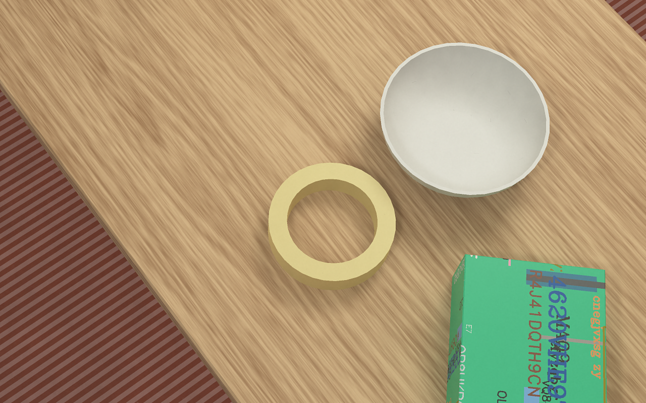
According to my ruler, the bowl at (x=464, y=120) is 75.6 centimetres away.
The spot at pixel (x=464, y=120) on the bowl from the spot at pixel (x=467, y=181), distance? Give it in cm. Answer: About 4.9 centimetres
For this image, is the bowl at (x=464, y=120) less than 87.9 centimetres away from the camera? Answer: Yes
